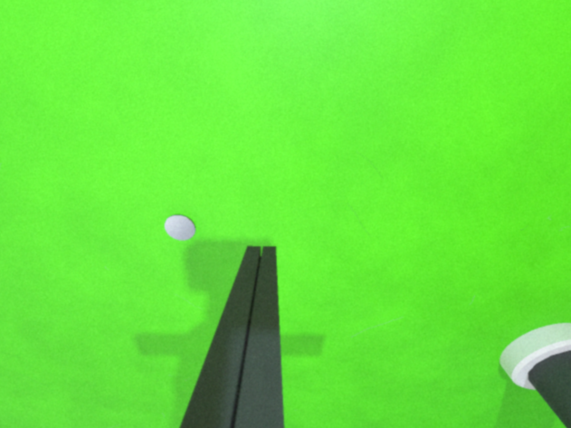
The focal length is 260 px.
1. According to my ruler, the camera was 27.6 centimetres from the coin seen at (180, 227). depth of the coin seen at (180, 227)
27.6 centimetres
